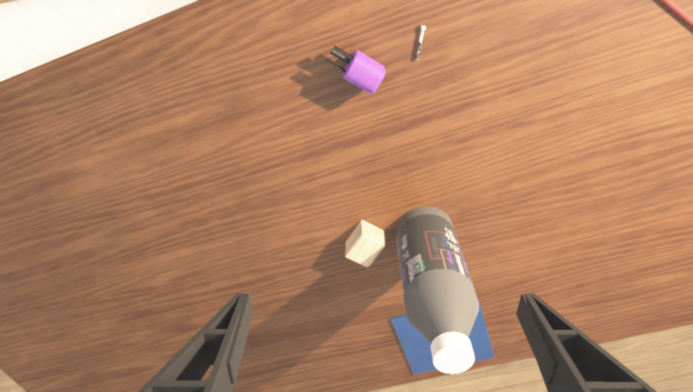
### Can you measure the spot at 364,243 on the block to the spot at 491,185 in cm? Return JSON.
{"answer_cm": 13.9}

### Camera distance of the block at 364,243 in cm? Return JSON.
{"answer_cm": 44.2}

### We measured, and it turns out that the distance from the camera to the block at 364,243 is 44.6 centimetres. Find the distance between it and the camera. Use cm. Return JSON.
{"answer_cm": 44.6}

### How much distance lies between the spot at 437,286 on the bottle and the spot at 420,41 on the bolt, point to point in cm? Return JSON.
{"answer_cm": 20.4}

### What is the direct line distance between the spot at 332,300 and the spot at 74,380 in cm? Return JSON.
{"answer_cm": 39.4}

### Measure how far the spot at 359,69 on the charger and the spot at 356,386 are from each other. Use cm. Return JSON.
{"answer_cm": 44.3}

